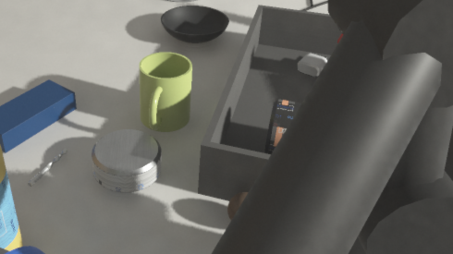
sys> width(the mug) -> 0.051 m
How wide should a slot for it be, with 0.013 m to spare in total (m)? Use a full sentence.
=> It works out to 0.064 m.
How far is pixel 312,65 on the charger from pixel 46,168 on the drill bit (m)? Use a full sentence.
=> Measured point to point, pixel 312,65 on the charger and pixel 46,168 on the drill bit are 0.331 m apart.
